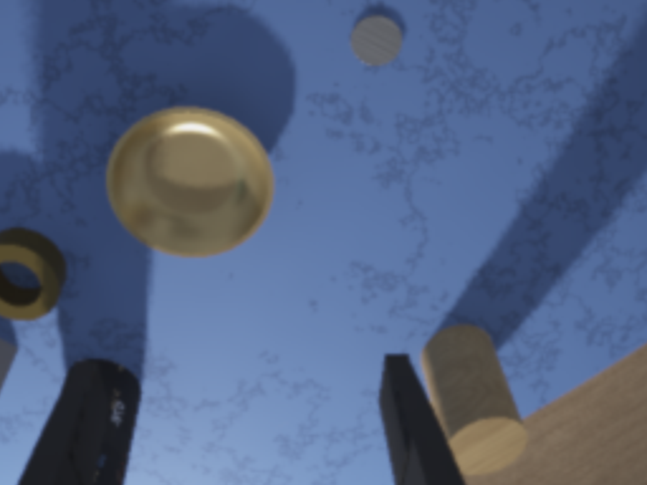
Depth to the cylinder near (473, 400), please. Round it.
0.34 metres.
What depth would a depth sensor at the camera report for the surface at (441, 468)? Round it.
0.13 metres.
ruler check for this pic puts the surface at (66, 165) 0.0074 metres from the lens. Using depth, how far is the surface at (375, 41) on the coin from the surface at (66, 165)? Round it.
0.17 metres.
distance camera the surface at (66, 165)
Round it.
I think there's been a mix-up: it looks like 0.32 metres, not 0.0074 metres.
